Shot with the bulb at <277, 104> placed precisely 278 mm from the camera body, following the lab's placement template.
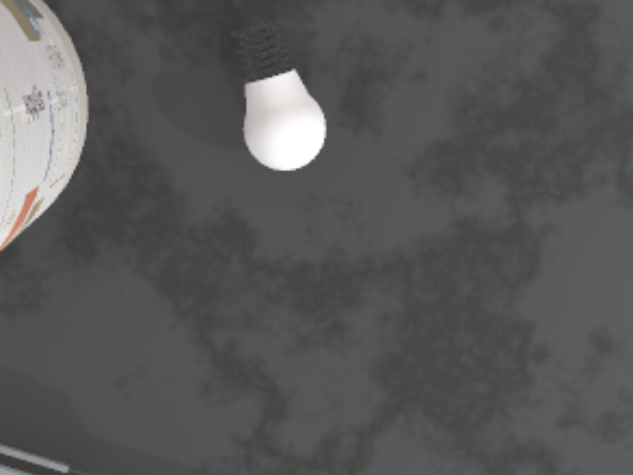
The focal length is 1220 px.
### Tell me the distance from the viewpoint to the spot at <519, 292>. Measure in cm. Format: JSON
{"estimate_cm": 30.6}

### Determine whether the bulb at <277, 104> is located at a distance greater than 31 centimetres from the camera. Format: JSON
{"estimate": false}

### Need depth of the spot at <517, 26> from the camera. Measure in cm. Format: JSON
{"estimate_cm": 29.5}

